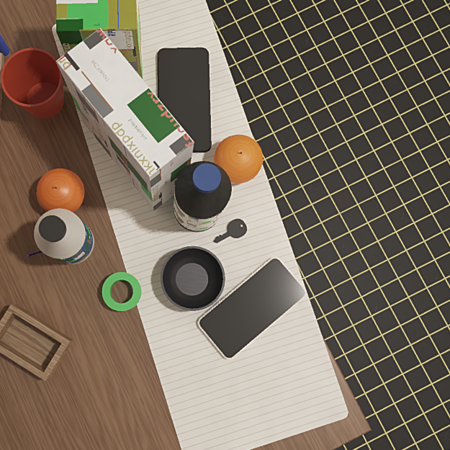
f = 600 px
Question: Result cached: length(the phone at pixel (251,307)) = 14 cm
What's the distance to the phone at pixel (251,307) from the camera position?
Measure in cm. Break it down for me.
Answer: True size ~ 14.0 cm (your figure)
Endpoints: (211, 341), (292, 273)
Apparent size = sqrt((292 - 211)**2 + (341 - 273)**2) = 106 px
Distance from the camera = focal length * true size / apparent size = 600 * 14.0 / 106 = 79.2 cm
